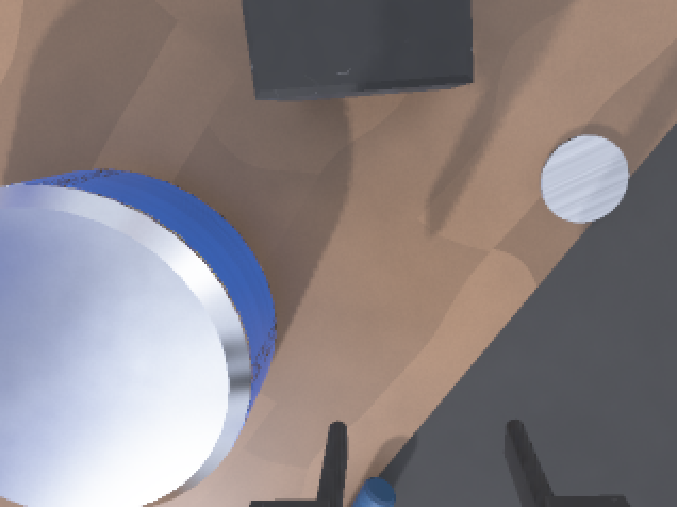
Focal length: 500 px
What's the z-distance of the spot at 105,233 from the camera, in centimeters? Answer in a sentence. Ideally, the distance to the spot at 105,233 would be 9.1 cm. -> The scene depth at the spot at 105,233 is 11 centimetres.
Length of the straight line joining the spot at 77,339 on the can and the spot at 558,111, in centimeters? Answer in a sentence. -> The direct distance between the spot at 77,339 on the can and the spot at 558,111 works out to 12.8 centimetres.
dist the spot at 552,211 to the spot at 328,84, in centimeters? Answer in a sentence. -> Measured in 3D, the distance from the spot at 552,211 to the spot at 328,84 is 7.5 centimetres.
